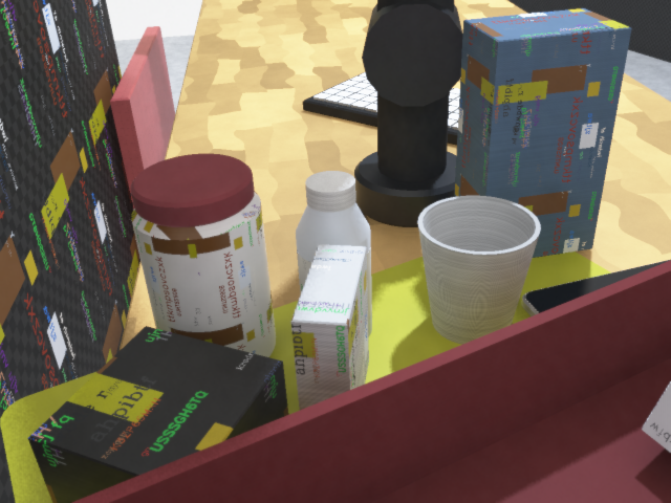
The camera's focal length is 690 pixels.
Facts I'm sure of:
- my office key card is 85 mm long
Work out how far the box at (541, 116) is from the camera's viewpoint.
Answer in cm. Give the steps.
Real size ~ 17.9 cm
Opposite edges: (534, 257), (548, 12)
Size in pixels = sqrt((548 - 534)**2 + (257 - 12)**2) = 245 px
Distance from the camera = focal length * real size / size in pixels = 690 * 17.9 / 245 = 50.4 cm
